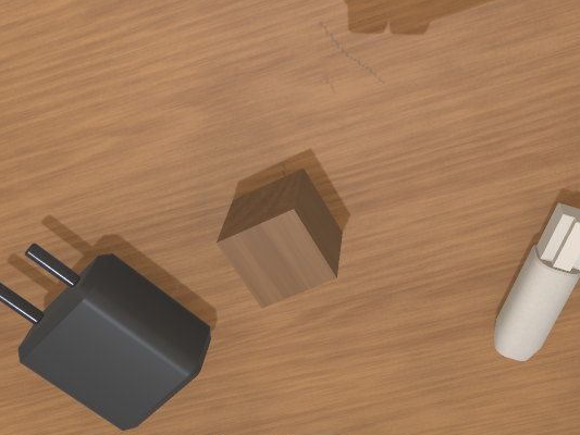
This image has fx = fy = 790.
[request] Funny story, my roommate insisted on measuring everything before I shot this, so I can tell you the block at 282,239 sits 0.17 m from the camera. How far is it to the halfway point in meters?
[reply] That would be 0.085 m.
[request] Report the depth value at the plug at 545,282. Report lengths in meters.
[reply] Depth: 0.177 m.
